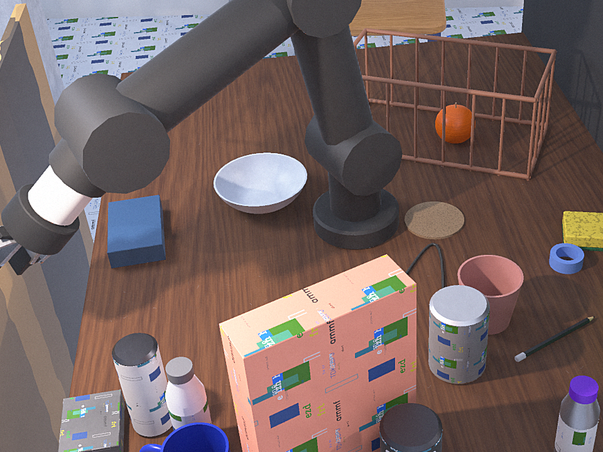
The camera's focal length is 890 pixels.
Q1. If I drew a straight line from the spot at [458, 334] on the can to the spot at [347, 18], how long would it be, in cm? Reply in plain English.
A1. The Euclidean distance from the spot at [458, 334] on the can to the spot at [347, 18] measures 42.1 centimetres.

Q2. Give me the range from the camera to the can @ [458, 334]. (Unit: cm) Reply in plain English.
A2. Measured from the camera, the can @ [458, 334] is 106.8 centimetres away.

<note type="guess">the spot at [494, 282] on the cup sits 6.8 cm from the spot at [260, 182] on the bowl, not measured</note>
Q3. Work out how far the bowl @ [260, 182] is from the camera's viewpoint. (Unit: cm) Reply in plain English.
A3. Relative to the camera, the bowl @ [260, 182] sits at a depth of 151.1 centimetres.

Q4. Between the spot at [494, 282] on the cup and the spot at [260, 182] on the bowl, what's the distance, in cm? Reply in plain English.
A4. From the spot at [494, 282] on the cup to the spot at [260, 182] on the bowl it is 47.2 centimetres.

